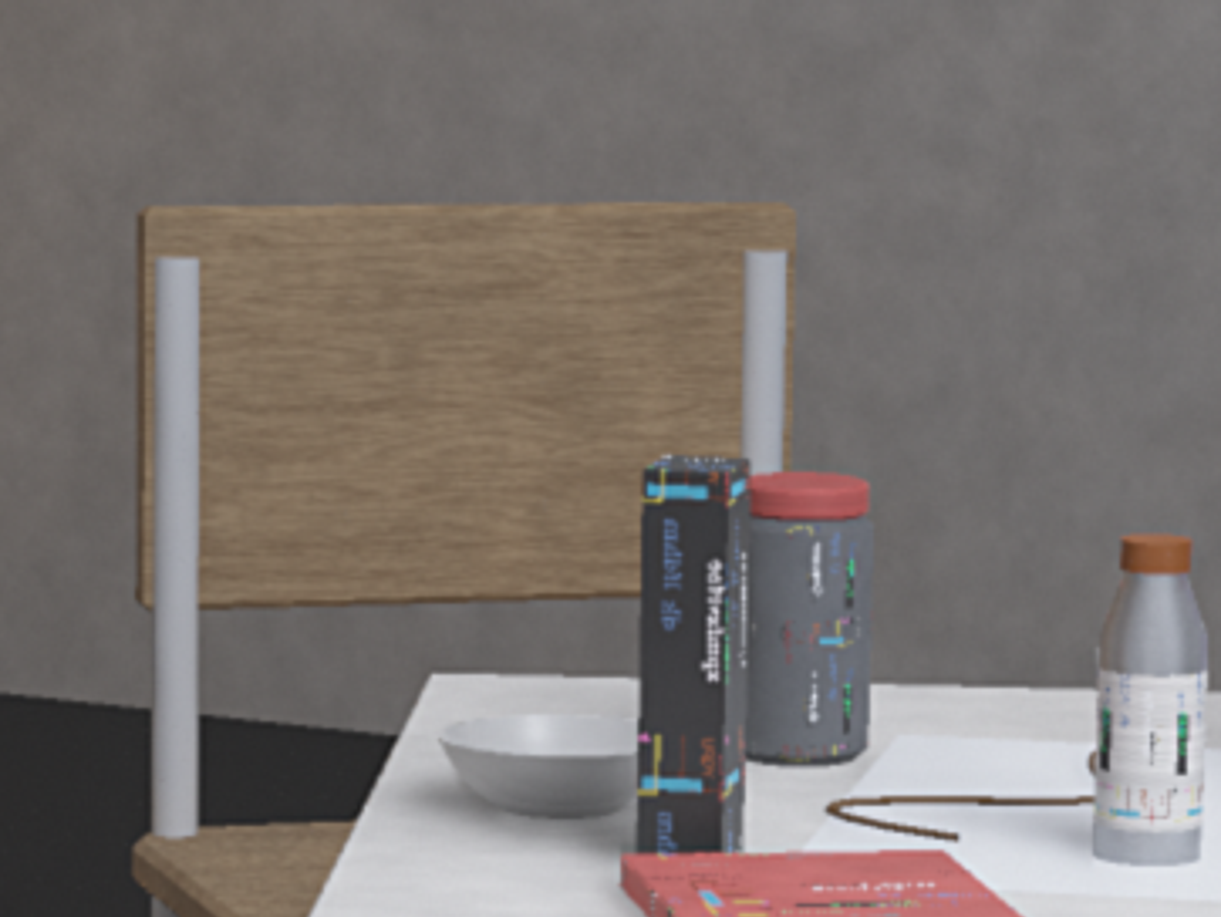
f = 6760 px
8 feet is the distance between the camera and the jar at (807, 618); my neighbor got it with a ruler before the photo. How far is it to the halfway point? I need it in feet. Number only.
4

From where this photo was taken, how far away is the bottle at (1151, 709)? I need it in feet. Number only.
7

